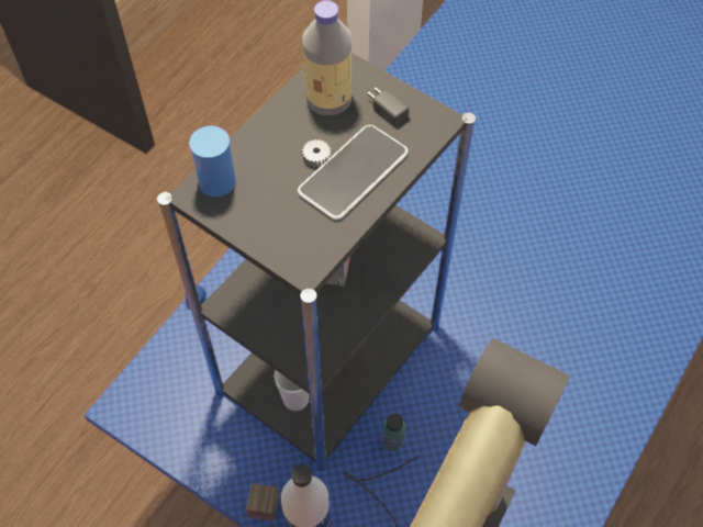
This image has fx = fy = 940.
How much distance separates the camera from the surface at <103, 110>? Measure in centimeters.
284.5 cm.
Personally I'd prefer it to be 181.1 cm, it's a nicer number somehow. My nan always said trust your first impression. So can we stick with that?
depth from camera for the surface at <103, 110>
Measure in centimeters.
284.5 cm.
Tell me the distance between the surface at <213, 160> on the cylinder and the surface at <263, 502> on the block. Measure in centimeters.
70.6 cm.
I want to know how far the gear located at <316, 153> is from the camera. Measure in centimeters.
129.9 cm.
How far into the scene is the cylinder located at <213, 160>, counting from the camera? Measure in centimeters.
119.6 cm.
